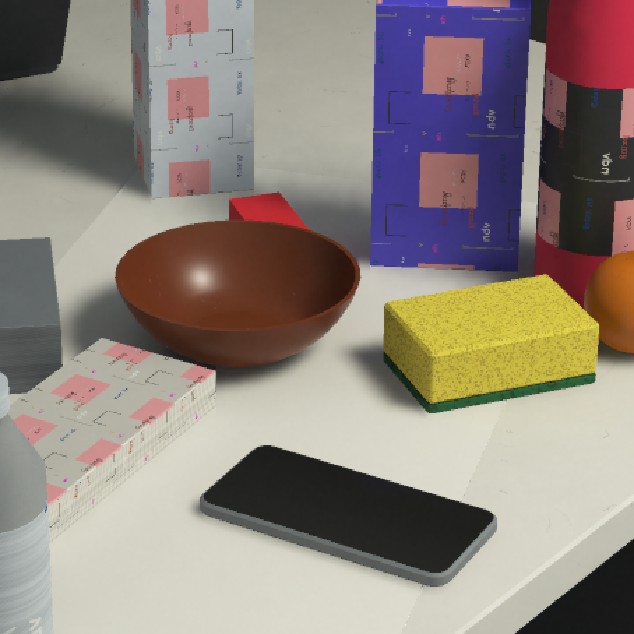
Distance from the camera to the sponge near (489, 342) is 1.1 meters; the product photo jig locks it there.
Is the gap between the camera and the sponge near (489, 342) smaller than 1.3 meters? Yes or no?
yes
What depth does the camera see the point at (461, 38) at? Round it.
The camera is 1.2 meters from the point at (461, 38).
